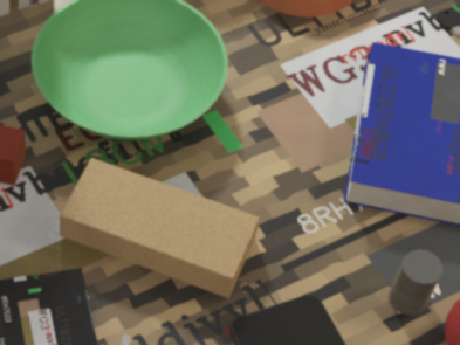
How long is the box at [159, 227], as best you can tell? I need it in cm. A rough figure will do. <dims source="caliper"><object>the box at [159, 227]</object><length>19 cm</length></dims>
The true length of the box at [159, 227], not its pixel size, is 19 cm.
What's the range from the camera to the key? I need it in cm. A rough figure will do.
The depth of the key is 145 cm.
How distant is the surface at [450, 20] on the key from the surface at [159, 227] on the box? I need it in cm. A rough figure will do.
Between the surface at [159, 227] on the box and the surface at [450, 20] on the key, the distance is 48 cm.
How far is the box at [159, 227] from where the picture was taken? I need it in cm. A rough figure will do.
Relative to the camera, the box at [159, 227] sits at a depth of 125 cm.
